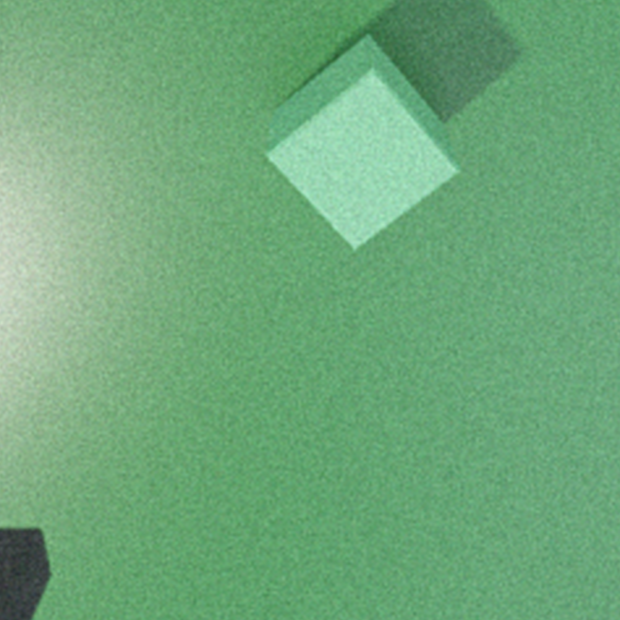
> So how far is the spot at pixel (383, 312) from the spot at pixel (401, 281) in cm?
1.2 cm
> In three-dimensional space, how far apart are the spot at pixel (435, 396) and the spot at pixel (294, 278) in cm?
5.9 cm
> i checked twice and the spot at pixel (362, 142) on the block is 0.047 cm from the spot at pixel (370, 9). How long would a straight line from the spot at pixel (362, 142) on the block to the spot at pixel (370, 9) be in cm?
That 0.047 cm doesn't fit this picture. I'd estimate 4 cm.
